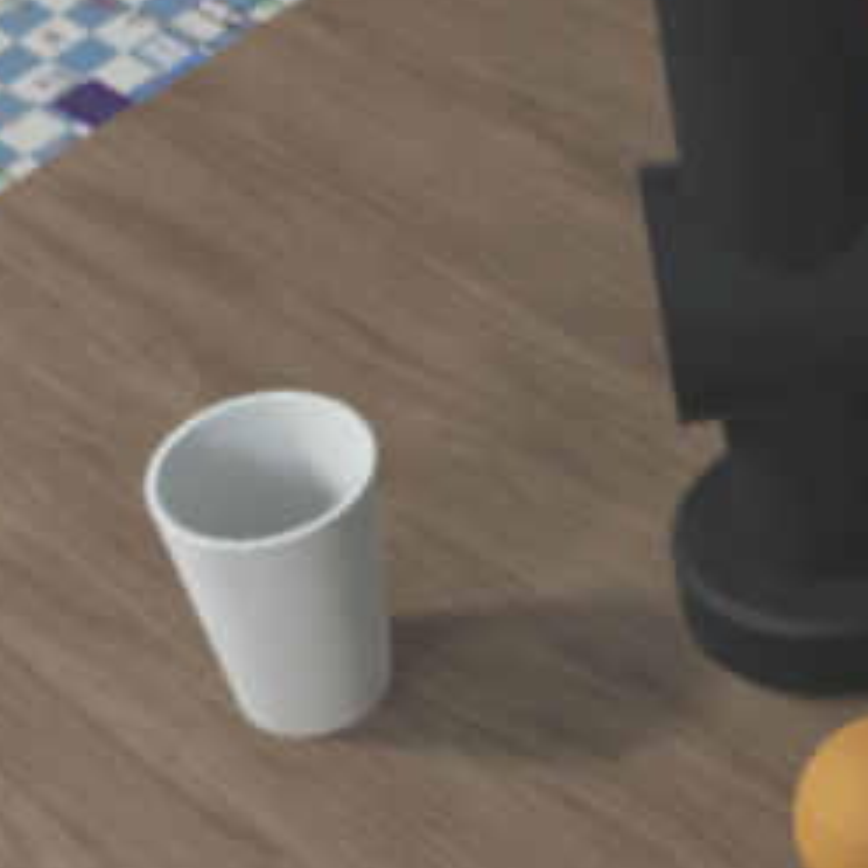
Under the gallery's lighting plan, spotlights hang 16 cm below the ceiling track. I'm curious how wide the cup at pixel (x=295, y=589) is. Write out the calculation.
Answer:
Distance ≈ 138.1 cm
Opposite edges: (178, 572), (381, 556)
Size in the image = √((381 - 178)² + (572 - 556)²) = 204 px
Focal length ≈ 4200 px
Physical size = distance × size in the image / focal length = 138.1 × 204 / 4200 = 6.7 cm
